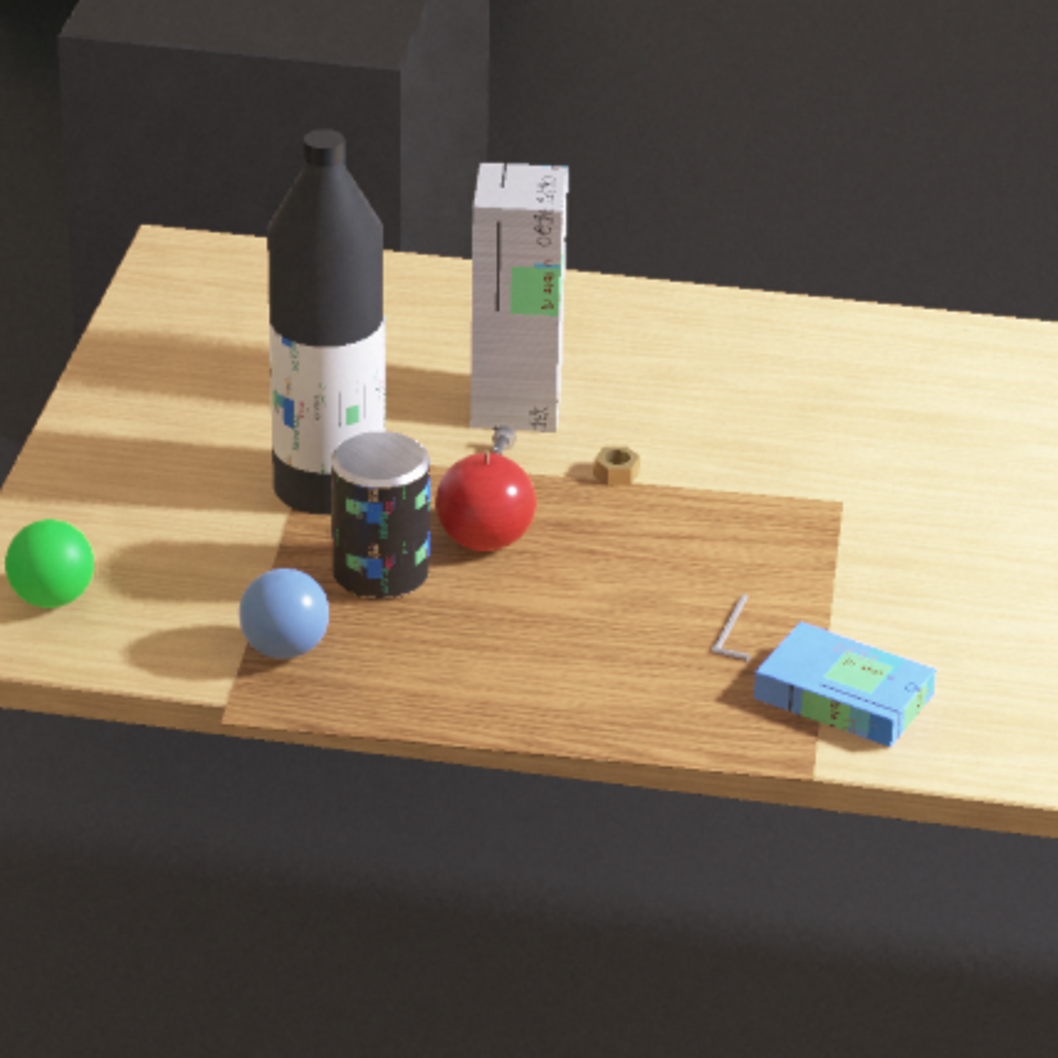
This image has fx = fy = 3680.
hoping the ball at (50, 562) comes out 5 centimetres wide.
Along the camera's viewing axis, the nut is 292 centimetres out.
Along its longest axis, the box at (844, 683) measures 12 centimetres.
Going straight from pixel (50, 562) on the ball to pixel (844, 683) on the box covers 59 centimetres.
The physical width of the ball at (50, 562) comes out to 6 centimetres.
